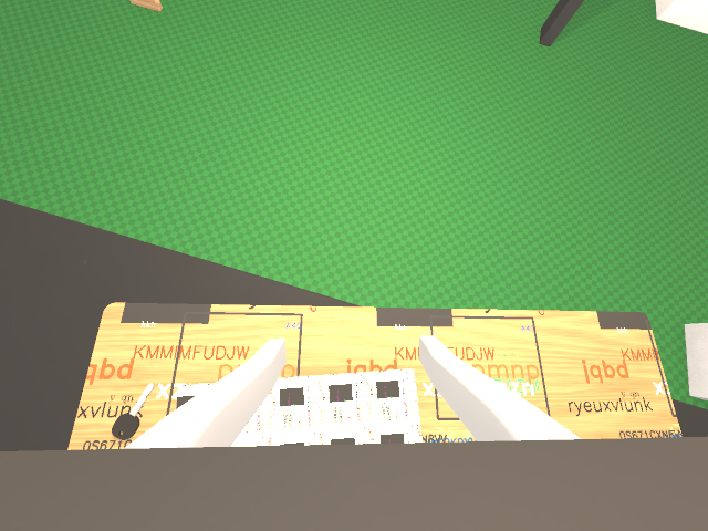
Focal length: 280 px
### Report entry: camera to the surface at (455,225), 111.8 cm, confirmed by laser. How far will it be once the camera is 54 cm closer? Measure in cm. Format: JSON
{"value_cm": 57.8}

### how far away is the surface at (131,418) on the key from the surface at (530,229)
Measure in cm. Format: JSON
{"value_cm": 132.3}

